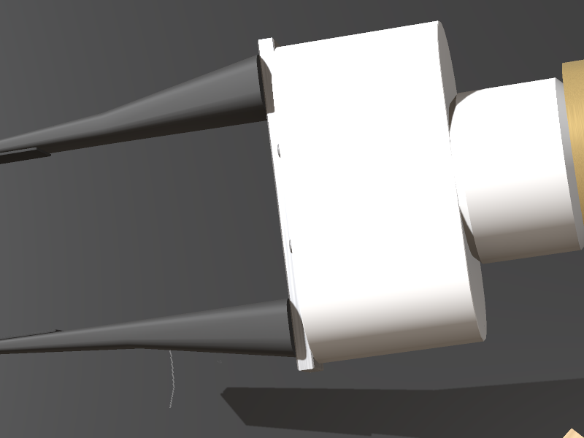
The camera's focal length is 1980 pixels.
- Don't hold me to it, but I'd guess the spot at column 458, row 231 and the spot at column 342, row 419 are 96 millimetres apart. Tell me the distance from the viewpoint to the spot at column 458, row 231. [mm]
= 672
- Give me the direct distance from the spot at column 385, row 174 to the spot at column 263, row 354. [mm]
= 80
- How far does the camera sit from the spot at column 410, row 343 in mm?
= 687
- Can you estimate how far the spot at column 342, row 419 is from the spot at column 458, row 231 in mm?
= 195
